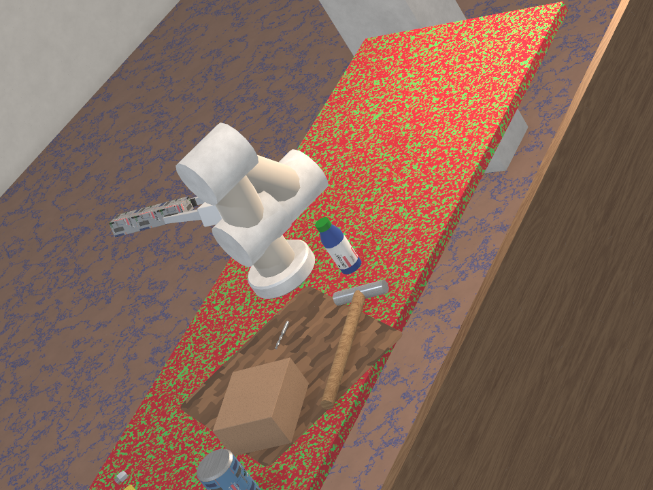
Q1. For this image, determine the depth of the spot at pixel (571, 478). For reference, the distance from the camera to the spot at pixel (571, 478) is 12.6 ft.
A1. 12.6 ft

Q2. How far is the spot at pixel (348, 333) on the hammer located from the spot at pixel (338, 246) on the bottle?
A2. 0.9 ft

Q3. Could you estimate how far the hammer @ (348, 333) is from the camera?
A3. 13.2 ft

